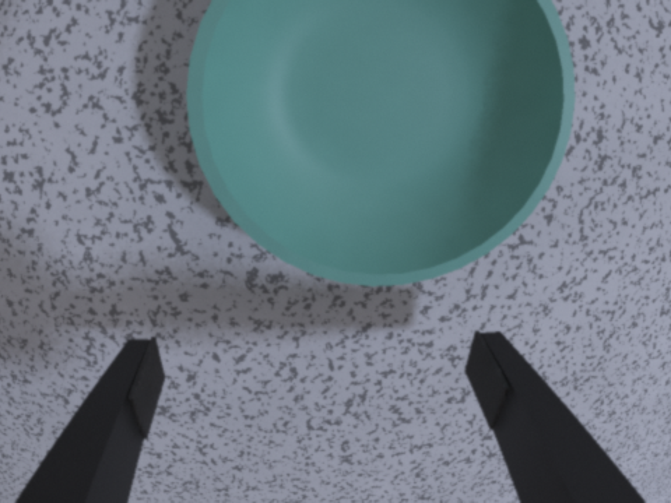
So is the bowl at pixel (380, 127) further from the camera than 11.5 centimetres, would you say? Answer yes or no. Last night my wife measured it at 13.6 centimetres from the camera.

Yes.

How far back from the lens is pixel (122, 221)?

14.7 centimetres.

